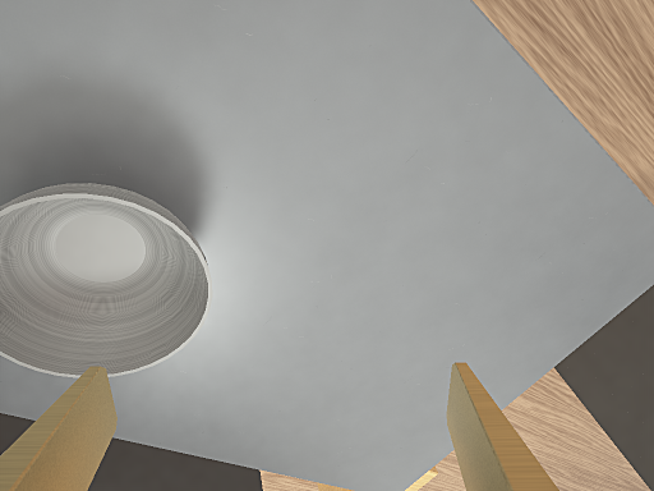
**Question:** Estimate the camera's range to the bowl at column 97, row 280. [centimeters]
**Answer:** 39.5 cm

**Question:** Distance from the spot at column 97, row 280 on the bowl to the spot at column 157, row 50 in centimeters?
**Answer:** 18.6 cm

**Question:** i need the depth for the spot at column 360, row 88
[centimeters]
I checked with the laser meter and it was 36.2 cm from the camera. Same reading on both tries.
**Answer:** 36.2 cm

